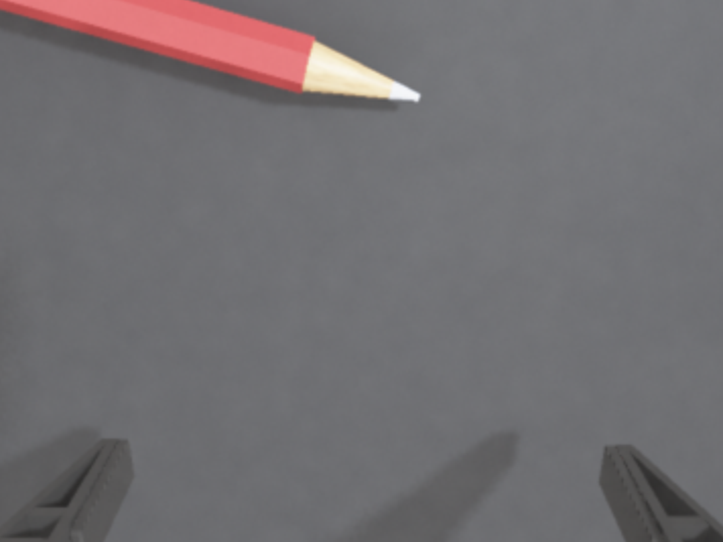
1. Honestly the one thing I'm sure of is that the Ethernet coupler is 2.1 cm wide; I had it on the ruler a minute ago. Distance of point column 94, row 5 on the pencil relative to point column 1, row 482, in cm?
Roughly 12.8 cm.
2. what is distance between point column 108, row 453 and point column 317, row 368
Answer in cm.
Roughly 5.1 cm.
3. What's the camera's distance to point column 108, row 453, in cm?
Roughly 14.4 cm.
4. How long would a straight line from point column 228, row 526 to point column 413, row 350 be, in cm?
Roughly 7.4 cm.
